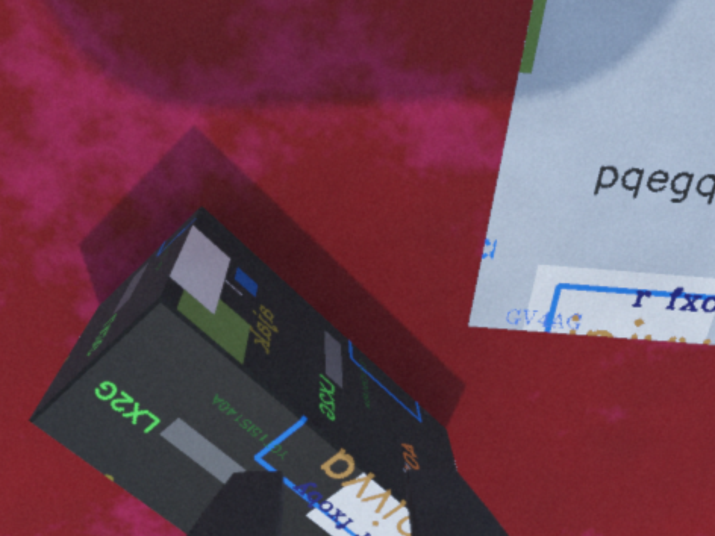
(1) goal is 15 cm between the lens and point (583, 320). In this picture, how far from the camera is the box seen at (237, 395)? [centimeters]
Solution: 14.2 cm
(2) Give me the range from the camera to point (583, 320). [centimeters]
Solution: 19.9 cm
